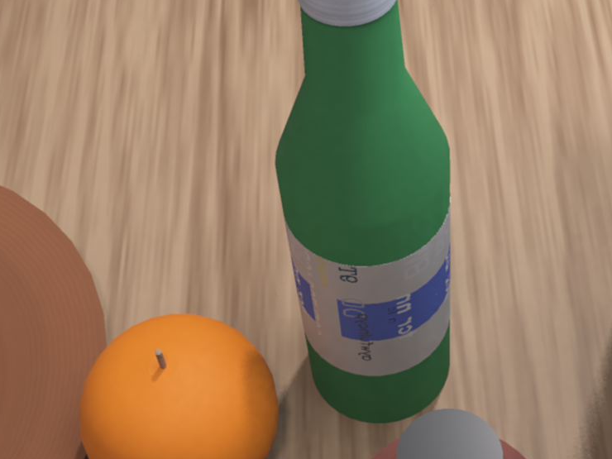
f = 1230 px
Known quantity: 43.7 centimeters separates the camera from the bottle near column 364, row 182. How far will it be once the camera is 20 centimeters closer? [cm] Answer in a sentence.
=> Going by the figure you gave, it's 23.7 centimeters.
